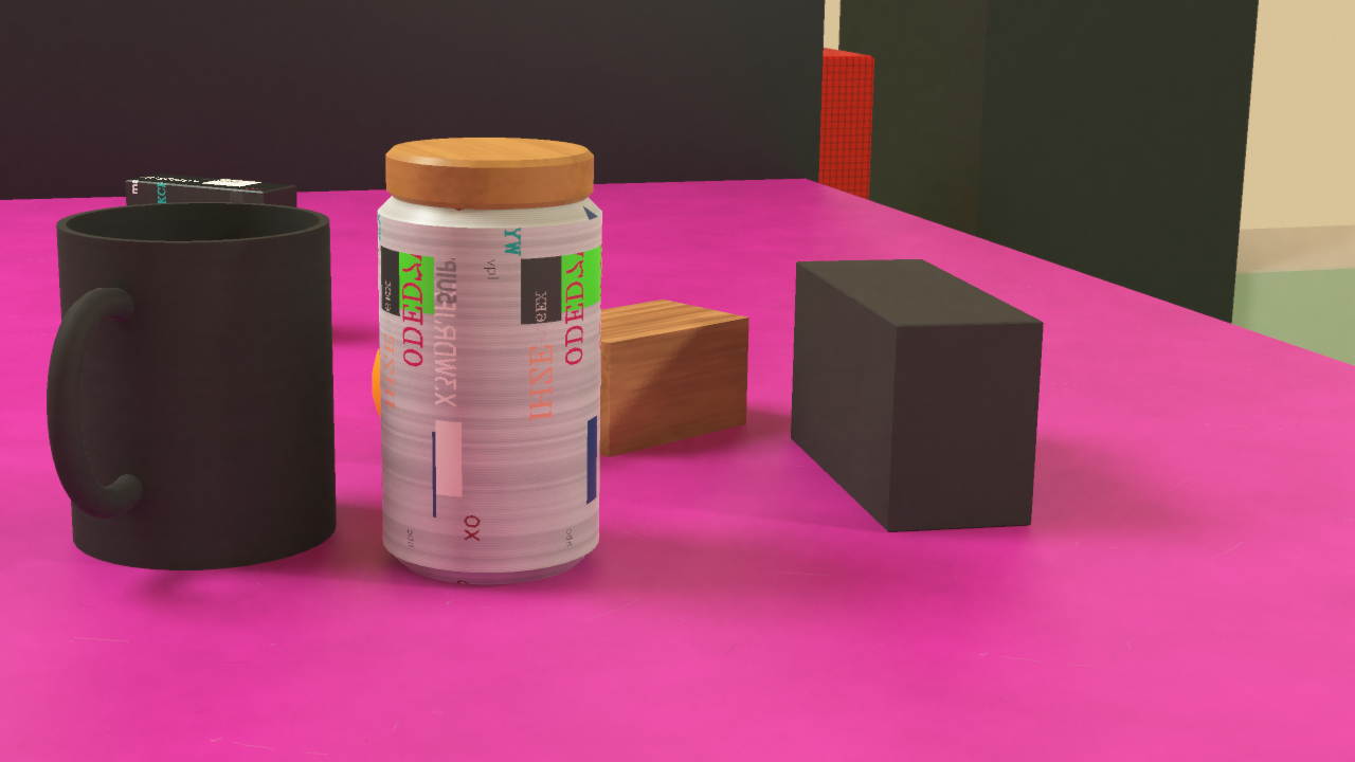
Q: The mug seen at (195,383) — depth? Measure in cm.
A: ~63.4 centimeters
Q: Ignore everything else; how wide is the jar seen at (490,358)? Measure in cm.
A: ~6.9 centimeters
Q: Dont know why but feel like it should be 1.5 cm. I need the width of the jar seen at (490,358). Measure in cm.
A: ~6.9 centimeters
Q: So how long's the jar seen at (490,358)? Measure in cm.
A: ~14.2 centimeters
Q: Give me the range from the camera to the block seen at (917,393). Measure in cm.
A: ~69.1 centimeters
